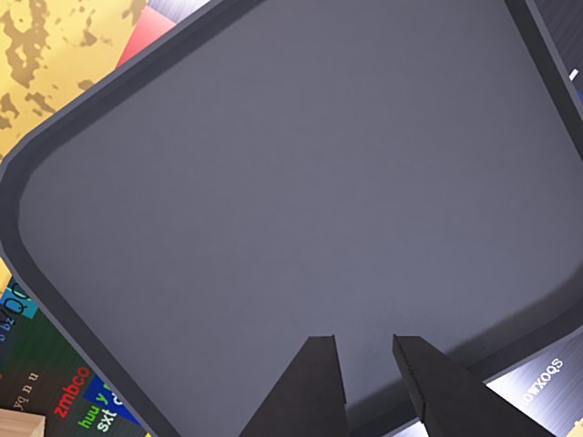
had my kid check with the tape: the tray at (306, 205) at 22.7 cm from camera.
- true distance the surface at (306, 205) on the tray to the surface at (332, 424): 15.2 cm
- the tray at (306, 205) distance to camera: 22.7 cm
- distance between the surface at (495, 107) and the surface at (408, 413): 17 cm
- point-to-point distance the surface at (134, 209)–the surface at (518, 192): 19.8 cm
